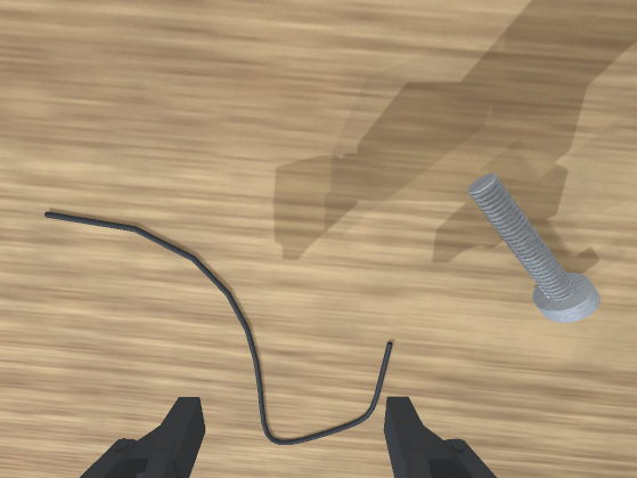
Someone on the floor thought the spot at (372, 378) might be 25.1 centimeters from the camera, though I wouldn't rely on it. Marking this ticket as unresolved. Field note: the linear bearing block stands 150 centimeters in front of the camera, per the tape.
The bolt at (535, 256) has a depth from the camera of 18.5 centimeters.
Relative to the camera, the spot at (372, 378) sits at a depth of 24 centimeters.
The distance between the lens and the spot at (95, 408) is 25.5 centimeters.
